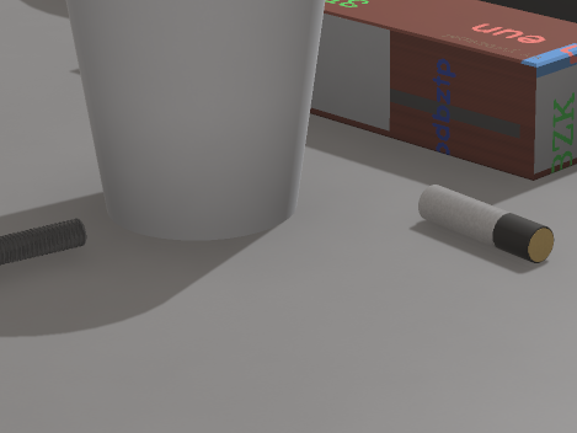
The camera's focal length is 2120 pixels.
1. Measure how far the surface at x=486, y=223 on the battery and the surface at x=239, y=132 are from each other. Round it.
7cm
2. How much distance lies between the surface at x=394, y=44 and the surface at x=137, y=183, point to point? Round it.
11cm
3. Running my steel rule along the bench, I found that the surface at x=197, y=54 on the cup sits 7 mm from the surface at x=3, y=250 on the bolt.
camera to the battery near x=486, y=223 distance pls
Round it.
58cm
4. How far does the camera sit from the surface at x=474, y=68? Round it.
64cm
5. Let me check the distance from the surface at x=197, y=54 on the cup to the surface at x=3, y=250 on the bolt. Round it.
7 mm can't be right. It looks like about 7cm.
